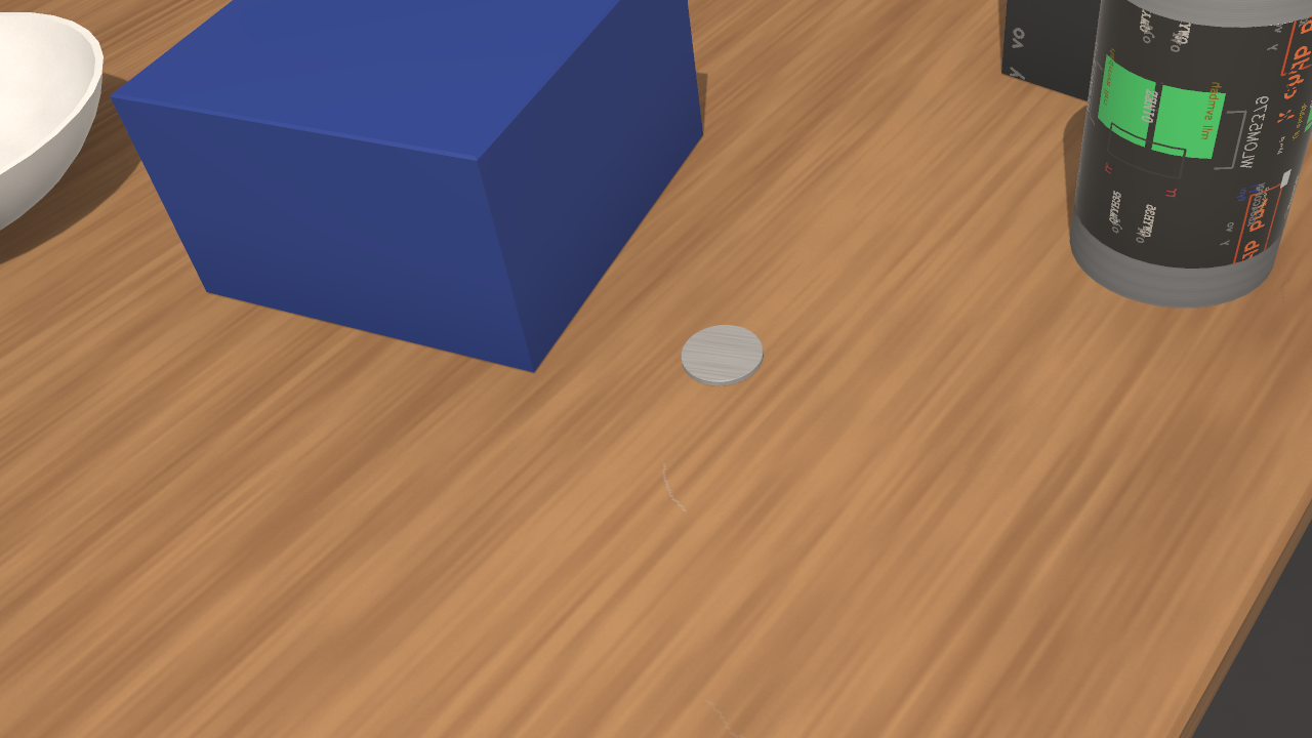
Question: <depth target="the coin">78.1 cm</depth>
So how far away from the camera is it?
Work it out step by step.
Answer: Distance from the camera = 78.1 cm (as stated)
So the depth is 78.1 cm.
